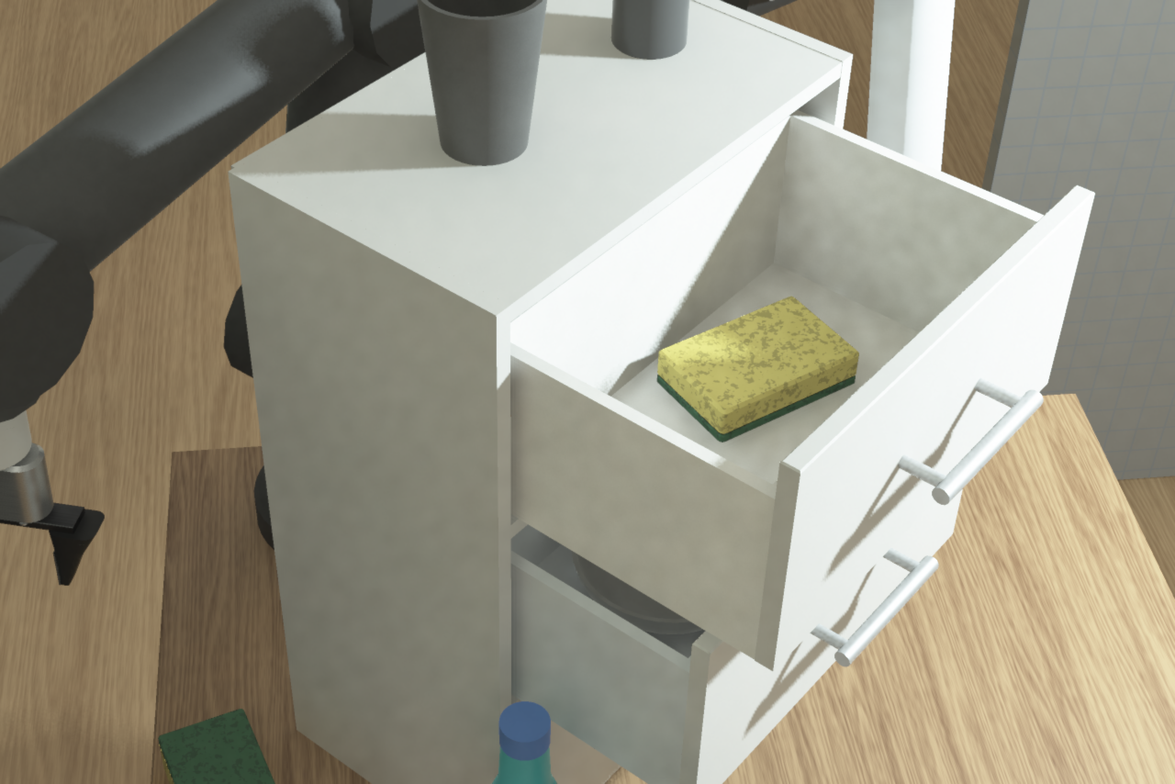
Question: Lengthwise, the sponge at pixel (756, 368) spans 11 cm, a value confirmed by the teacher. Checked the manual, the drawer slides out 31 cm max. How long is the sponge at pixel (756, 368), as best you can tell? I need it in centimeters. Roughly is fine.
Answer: 11 cm.

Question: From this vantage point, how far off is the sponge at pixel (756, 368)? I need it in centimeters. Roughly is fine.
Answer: 113 cm.

